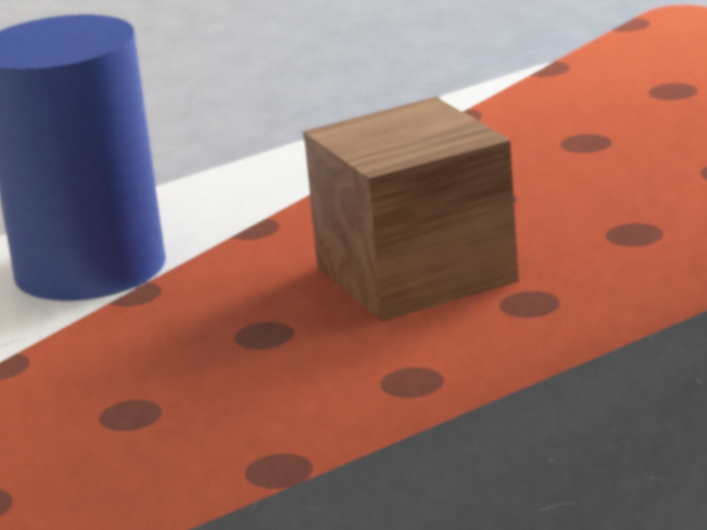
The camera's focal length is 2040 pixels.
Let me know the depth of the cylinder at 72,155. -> ~0.567 m
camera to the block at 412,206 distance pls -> ~0.545 m
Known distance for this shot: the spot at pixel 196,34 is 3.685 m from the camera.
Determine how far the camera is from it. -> 3.685 m
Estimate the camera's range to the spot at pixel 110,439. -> ~0.508 m
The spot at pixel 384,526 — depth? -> ~0.446 m
